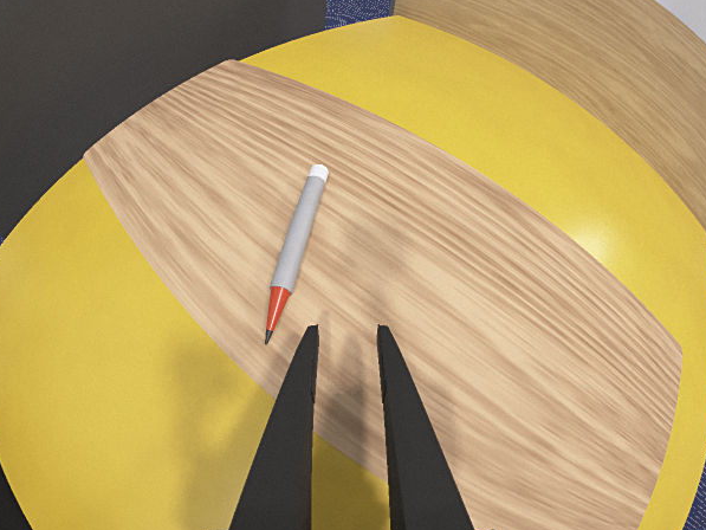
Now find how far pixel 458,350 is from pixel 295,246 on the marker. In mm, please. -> 114 mm
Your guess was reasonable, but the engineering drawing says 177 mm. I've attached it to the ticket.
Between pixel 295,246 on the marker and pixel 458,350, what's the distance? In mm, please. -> 177 mm
